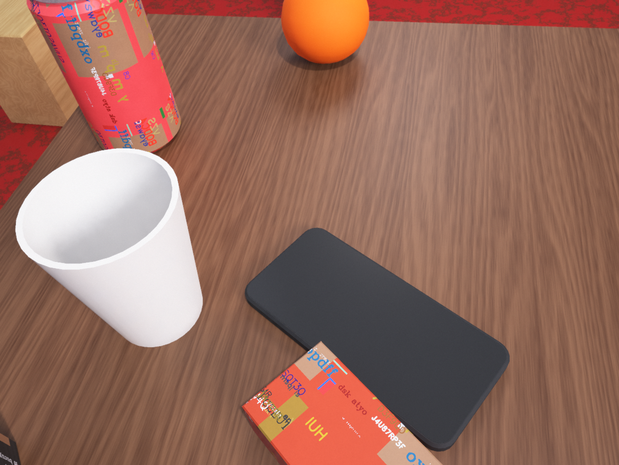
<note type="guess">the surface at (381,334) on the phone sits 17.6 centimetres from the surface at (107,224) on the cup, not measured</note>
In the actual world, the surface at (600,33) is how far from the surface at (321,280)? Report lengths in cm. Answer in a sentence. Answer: The segment joining the surface at (600,33) and the surface at (321,280) has a length of 36 centimetres.
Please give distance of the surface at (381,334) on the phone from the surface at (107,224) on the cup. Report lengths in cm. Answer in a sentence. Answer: Measured point to point, the surface at (381,334) on the phone and the surface at (107,224) on the cup are 16.5 centimetres apart.
